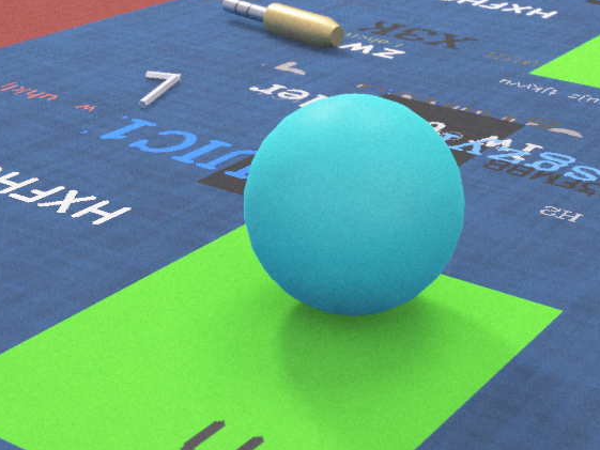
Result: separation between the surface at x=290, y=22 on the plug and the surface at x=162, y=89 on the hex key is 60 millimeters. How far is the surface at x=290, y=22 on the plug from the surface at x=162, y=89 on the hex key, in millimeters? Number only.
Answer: 60
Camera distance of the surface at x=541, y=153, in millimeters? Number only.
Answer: 275
